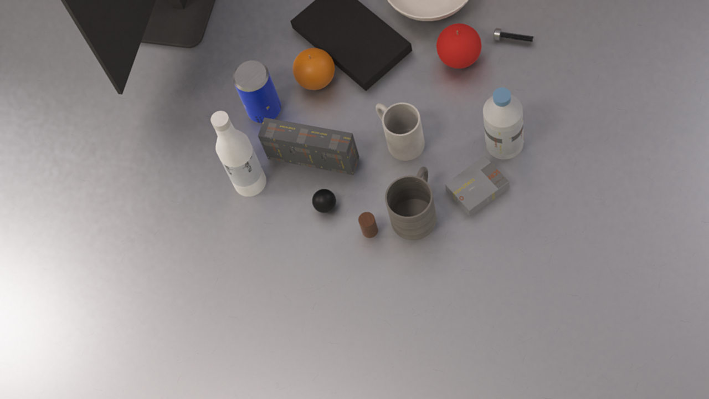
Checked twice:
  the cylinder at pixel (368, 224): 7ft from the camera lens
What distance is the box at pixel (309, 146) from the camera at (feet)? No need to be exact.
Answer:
That's 7ft.
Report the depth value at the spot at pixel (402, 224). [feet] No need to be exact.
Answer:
Depth: 7ft.
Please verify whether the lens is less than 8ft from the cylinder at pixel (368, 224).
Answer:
yep
